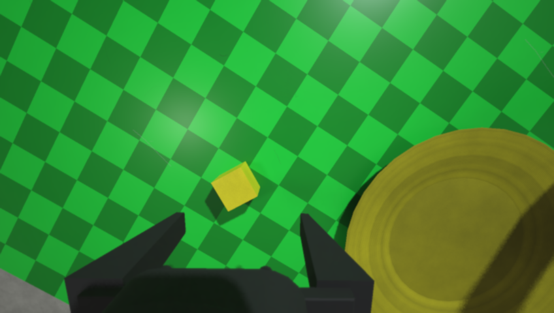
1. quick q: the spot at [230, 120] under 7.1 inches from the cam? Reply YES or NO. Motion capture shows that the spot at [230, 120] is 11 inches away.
NO
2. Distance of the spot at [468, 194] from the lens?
11.3 inches
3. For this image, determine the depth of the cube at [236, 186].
10 inches
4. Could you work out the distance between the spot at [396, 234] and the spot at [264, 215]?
6.6 inches
